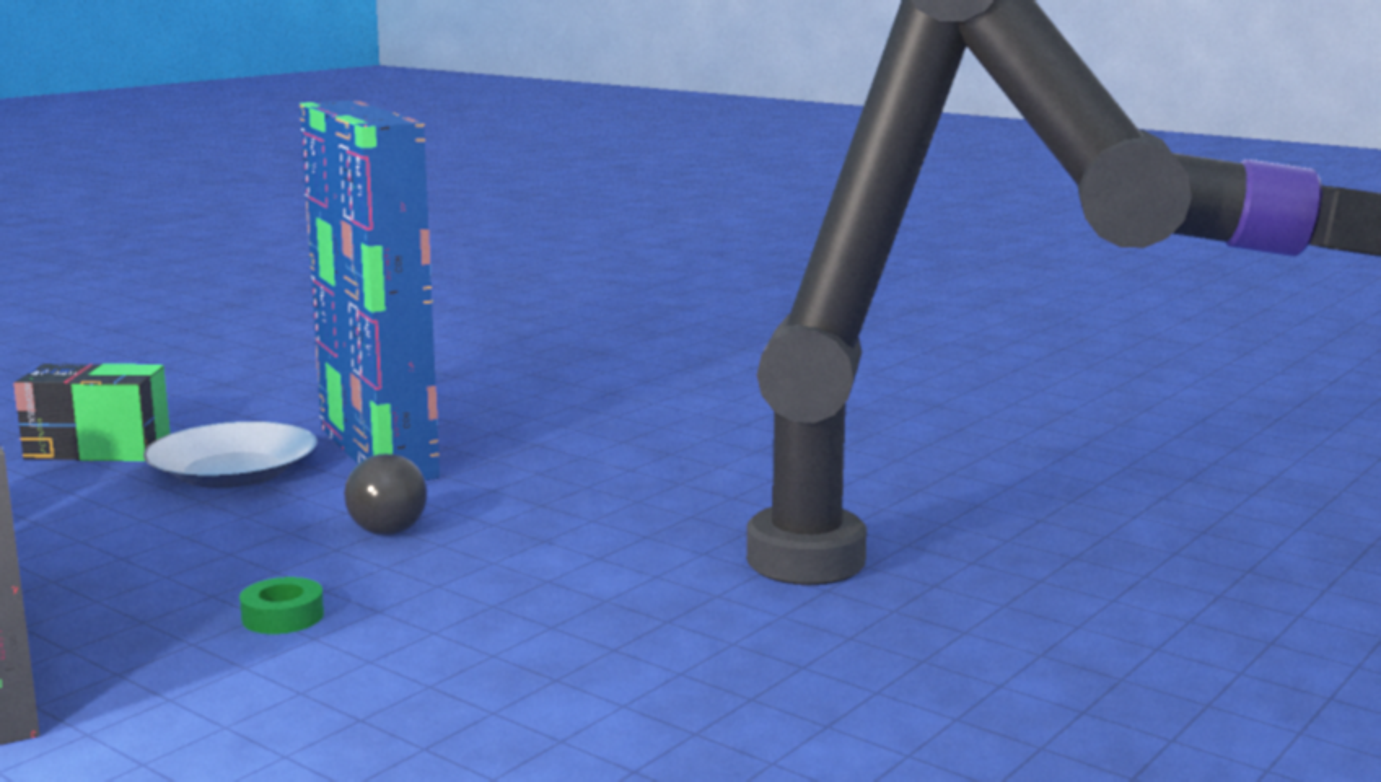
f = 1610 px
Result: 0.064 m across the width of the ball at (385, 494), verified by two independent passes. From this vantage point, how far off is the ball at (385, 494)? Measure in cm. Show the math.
Actual size = 6.4 cm (given)
Endpoints: (344, 494), (425, 494)
Apparent size = 425 - 344 = 81 px
Depth = focal length * actual size / apparent size = 1610 * 6.4 / 81 = 127.2 cm
